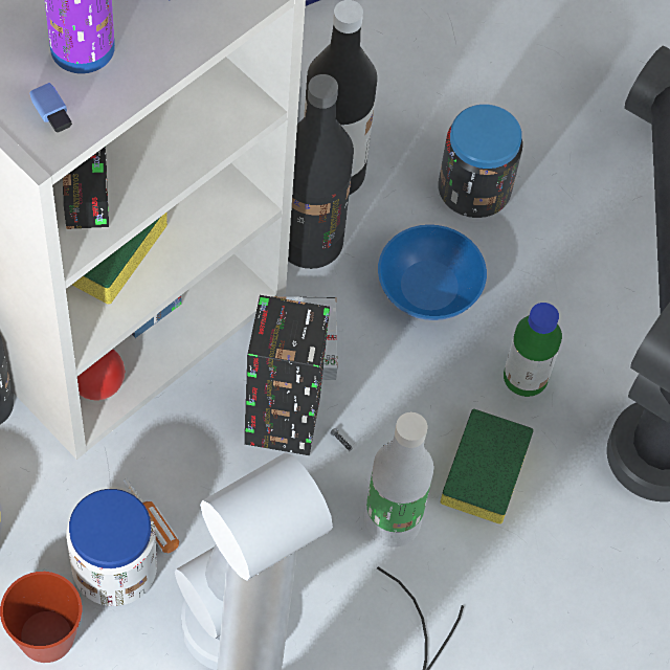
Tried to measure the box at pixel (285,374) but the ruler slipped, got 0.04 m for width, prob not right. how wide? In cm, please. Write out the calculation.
Distance ≈ 201.4 cm
Edges: (247, 370), (321, 379)
Size in pixels = √((321 - 247)² + (379 - 370)²) = 75 px
Focal length ≈ 2020 px
Real size = distance × size in pixels / focal length = 201.4 × 75 / 2020 = 7.5 cm
